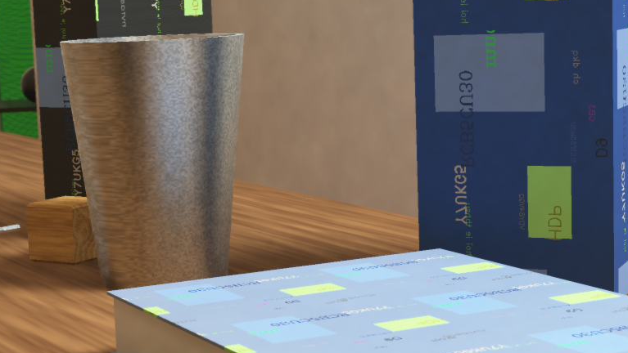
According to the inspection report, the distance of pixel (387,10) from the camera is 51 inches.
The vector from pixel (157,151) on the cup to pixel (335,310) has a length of 6 inches.
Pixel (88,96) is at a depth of 23 inches.
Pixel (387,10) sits 51 inches from the camera.
